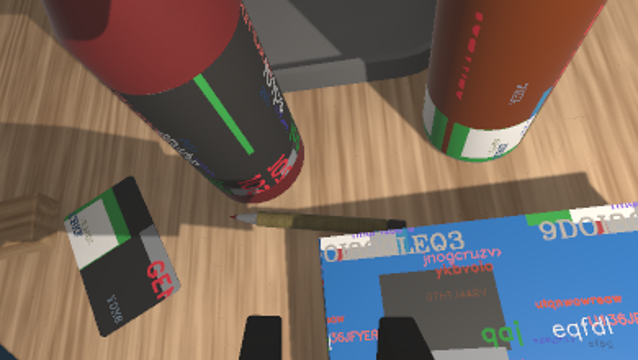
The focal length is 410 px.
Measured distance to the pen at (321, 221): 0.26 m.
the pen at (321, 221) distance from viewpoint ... 0.26 m
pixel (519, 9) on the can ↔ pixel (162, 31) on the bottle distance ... 0.12 m
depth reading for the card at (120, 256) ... 0.28 m
